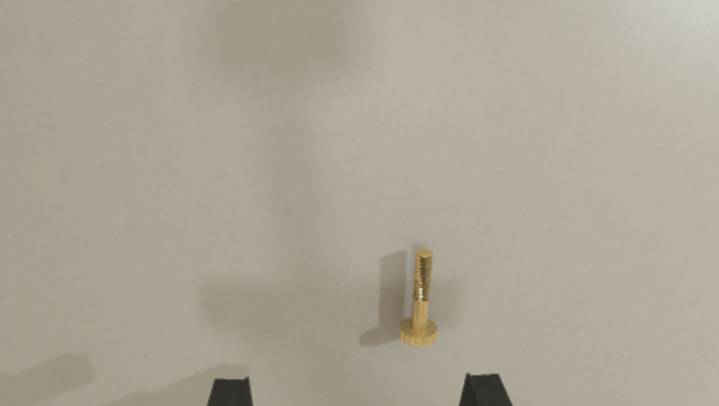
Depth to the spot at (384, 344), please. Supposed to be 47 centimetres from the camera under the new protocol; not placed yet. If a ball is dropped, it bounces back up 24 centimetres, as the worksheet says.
About 23 centimetres.
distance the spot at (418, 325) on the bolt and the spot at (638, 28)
About 18 centimetres.
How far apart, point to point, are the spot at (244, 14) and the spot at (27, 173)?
About 14 centimetres.
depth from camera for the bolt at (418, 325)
About 21 centimetres.
